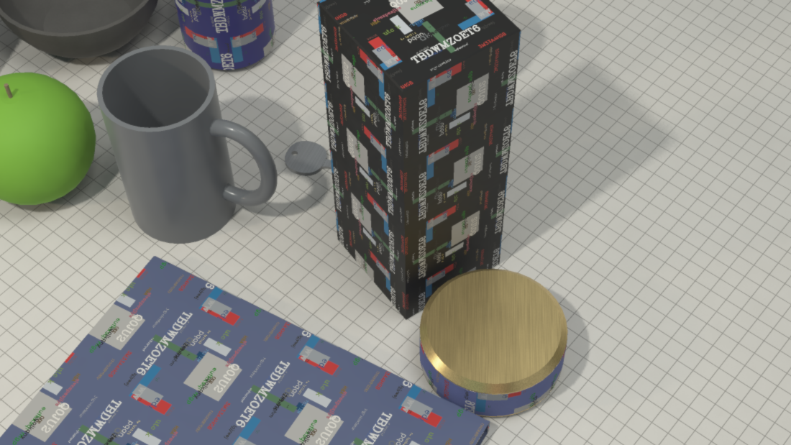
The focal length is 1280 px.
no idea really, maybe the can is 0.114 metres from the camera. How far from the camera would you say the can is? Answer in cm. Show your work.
Actual span ≈ 8.4 cm
Edges: (419, 342), (567, 342)
Span in the image = 567 - 419 = 148 px
Depth = focal length * actual span / span in the image = 1280 * 8.4 / 148 = 72.6 cm
